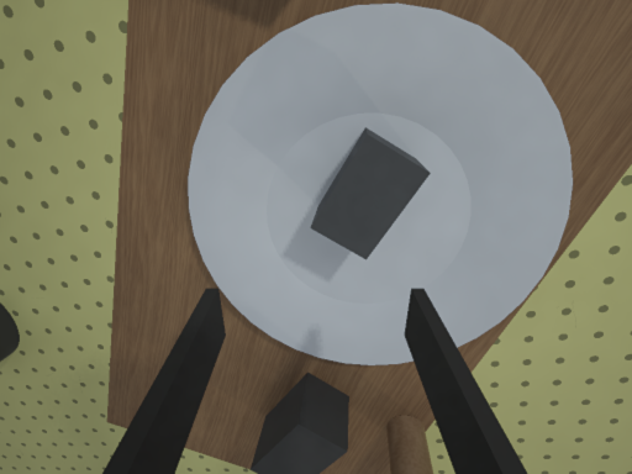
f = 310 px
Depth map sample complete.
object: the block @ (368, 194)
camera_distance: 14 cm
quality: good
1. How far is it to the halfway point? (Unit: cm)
7 cm
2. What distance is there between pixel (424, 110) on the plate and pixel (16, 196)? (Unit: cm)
25.9 cm
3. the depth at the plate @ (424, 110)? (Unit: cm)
15.2 cm
